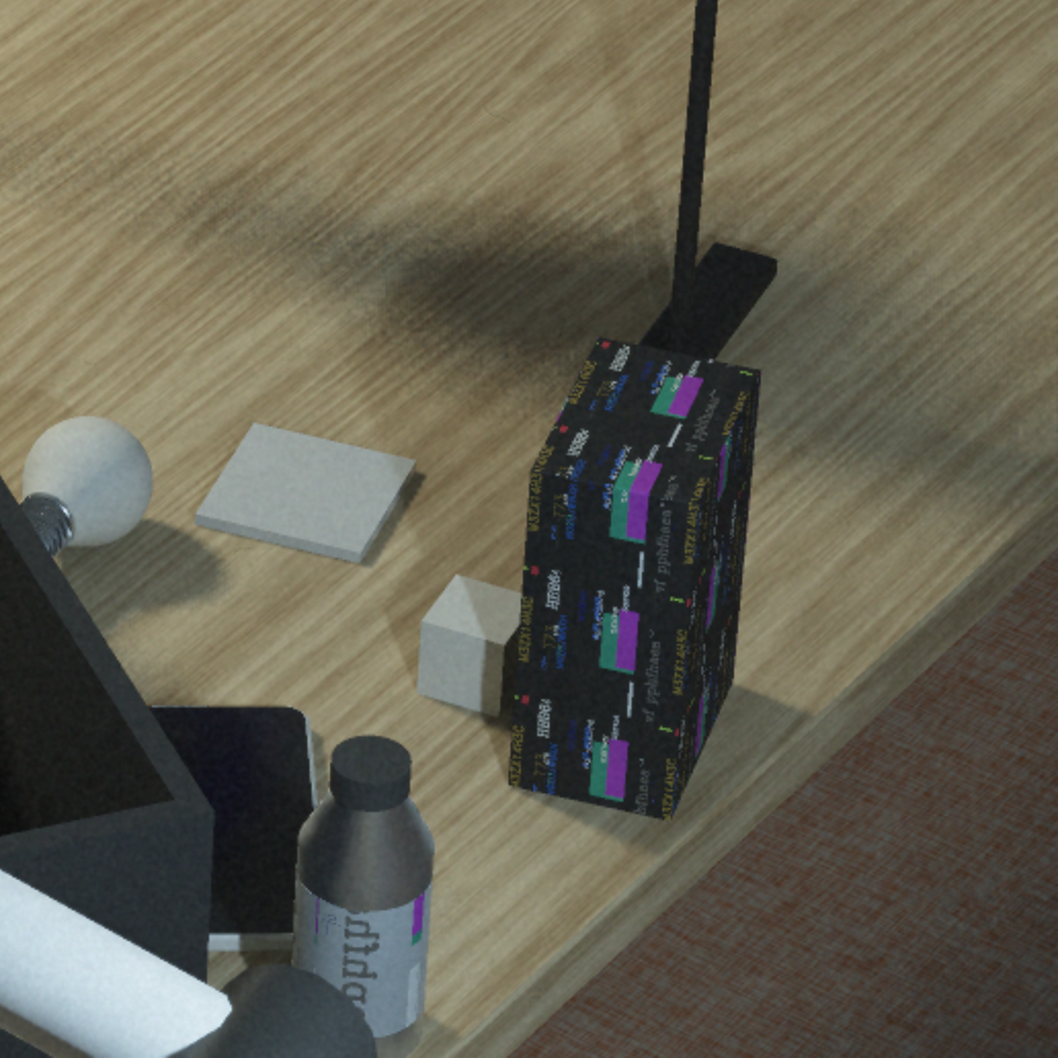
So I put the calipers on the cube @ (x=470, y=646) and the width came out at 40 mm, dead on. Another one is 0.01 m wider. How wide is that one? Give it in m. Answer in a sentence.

Going by the figure you gave, it's 0.05 m.

